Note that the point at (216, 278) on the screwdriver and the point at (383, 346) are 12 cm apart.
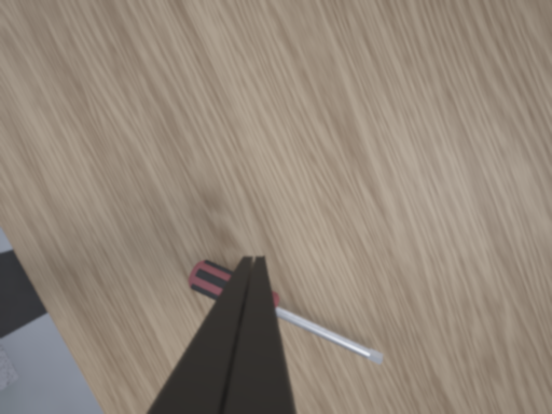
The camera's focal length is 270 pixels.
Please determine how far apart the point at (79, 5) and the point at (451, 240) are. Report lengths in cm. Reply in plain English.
The straight-line distance between the point at (79, 5) and the point at (451, 240) is 28 cm.
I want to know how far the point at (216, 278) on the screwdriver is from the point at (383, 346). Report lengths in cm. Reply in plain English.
From the point at (216, 278) on the screwdriver to the point at (383, 346) it is 12 cm.
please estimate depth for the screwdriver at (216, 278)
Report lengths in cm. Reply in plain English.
The screwdriver at (216, 278) is at a depth of 17 cm.
